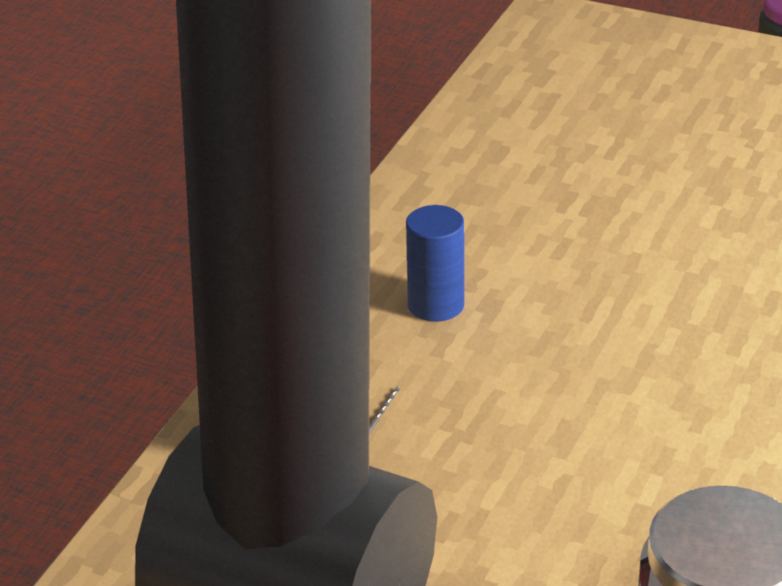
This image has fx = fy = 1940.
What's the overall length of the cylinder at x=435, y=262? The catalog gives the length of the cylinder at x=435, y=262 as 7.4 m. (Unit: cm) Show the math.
7.4 m can't be right, so I'll go by the picture.
Depth: about 122.9 cm
Endpoints: (434, 205), (434, 321)
Size in the image = 321 - 205 = 116 px
True size = depth * size in the image / focal length = 122.9 * 116 / 1940 = 7.3 cm
